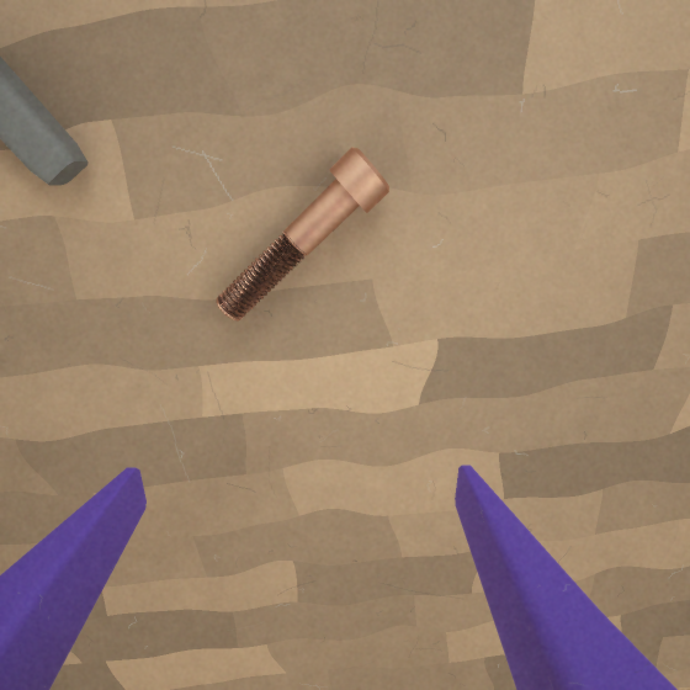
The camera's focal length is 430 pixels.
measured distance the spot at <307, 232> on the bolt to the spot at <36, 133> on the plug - 8.7 cm
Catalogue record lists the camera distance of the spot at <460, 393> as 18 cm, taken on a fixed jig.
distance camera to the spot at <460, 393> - 18 cm
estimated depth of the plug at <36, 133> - 12.8 cm
